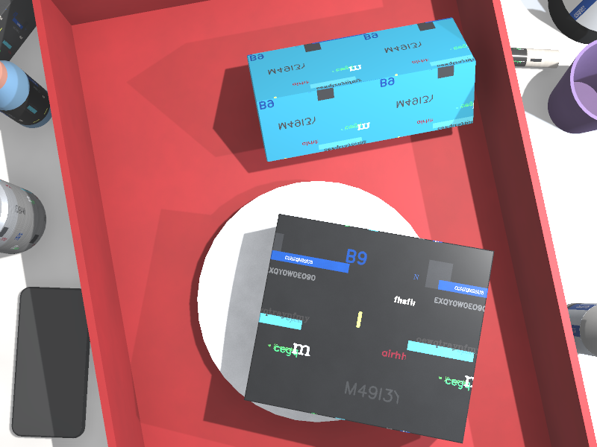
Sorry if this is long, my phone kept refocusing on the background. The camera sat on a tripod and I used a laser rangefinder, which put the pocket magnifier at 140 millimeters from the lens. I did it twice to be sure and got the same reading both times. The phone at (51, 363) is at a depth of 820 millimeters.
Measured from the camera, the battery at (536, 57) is 841 millimeters away.
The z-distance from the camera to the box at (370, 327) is 727 millimeters.
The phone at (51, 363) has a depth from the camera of 820 millimeters.
